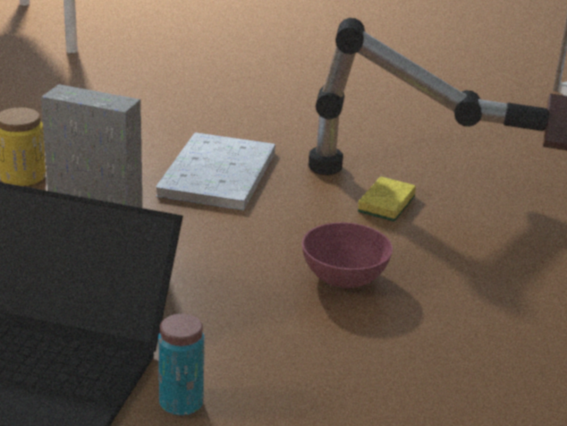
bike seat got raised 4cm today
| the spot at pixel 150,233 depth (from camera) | 157cm |
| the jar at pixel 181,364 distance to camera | 139cm |
